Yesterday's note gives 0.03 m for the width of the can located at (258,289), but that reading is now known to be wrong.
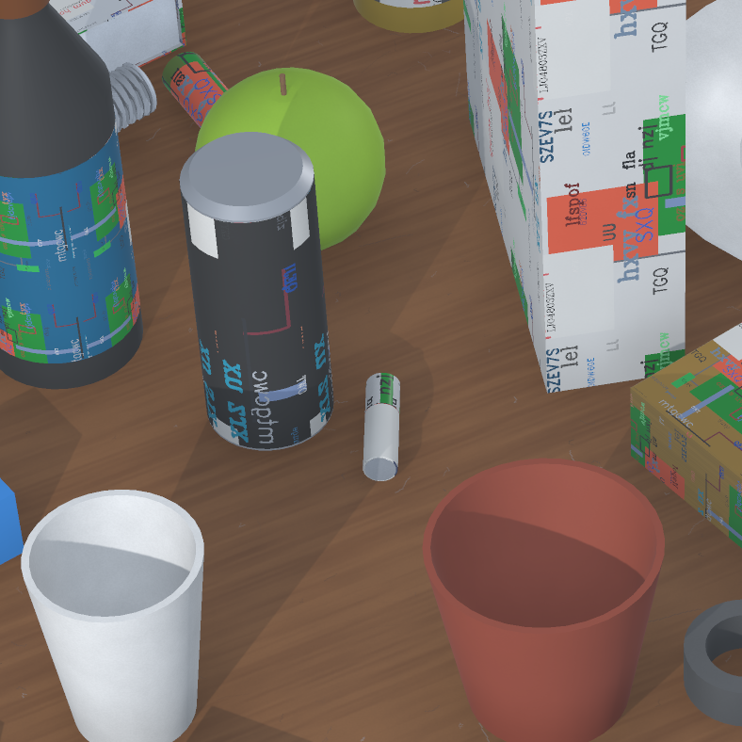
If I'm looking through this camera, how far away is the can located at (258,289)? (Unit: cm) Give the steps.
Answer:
True size ≈ 5.2 cm
Edges: (193, 297), (323, 284)
Apparent size = √((323 - 193)² + (297 - 284)²) = 131 px
Focal length ≈ 3790 px
Depth = focal length · true size / apparent size = 3790 · 5.2 / 131 = 150.4 cm
